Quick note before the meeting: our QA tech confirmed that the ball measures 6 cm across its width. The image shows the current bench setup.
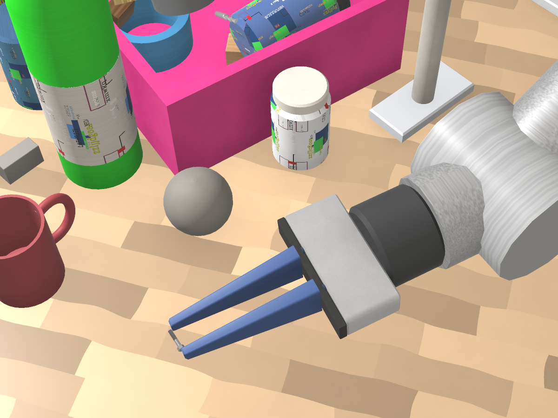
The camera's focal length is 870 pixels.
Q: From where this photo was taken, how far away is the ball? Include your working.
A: Physical span = 6.0 cm (from the question)
Edges: (163, 201), (232, 201)
Apparent span = 232 - 163 = 69 px
Depth = focal length * physical span / apparent span = 870 * 6.0 / 69 = 75.7 cm
